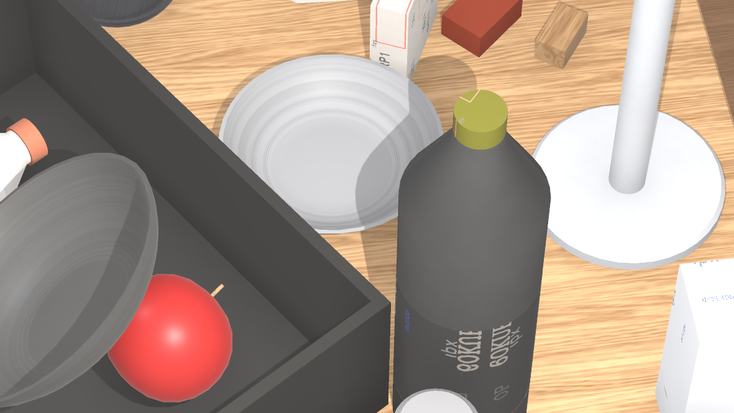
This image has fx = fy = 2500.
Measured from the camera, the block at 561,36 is 1.8 m away.
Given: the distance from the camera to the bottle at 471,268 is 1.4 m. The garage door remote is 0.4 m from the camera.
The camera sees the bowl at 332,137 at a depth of 1.7 m.
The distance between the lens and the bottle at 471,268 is 1.4 m.
